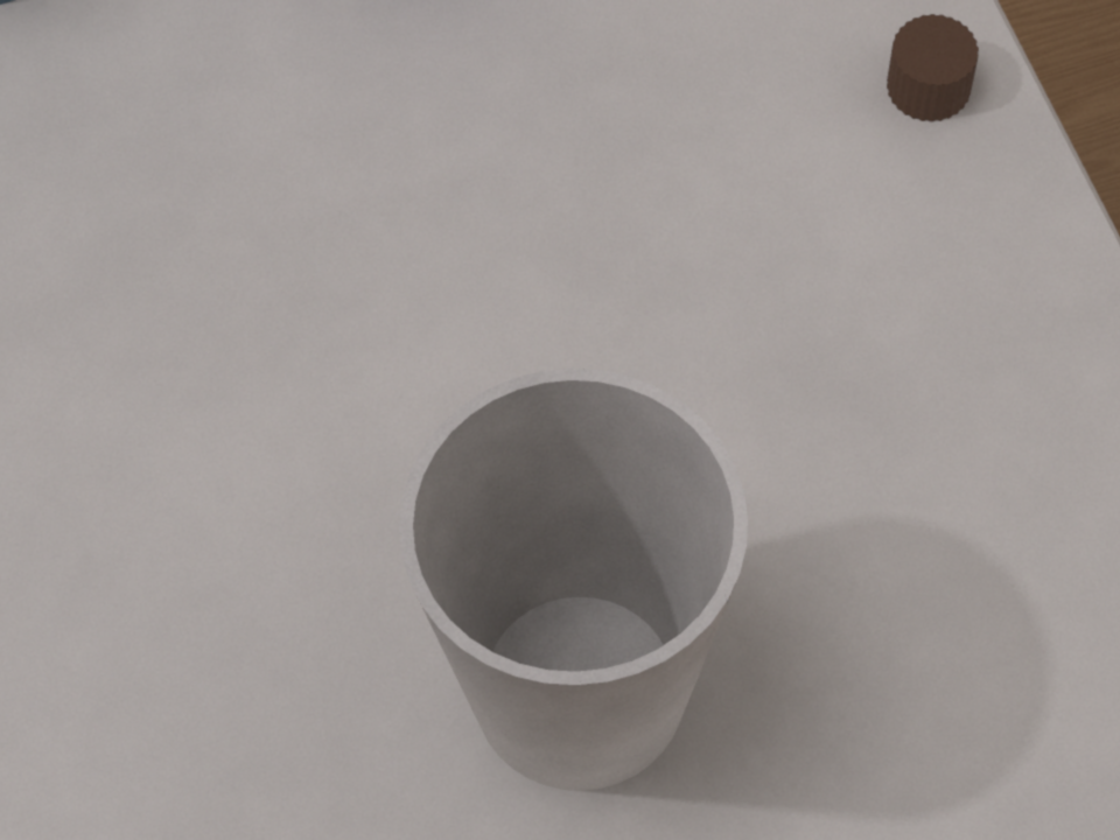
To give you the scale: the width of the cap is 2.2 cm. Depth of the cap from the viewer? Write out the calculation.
True size: about 2.2 cm (your figure)
Edge pixels: (891, 61), (973, 74)
Size in the image = sqrt((973 - 891)^2 + (74 - 61)^2) = 83 px
Focal length: about 2660 px
Depth = focal length * true size / size in the image = 2660 * 2.2 / 83 = 70.5 cm
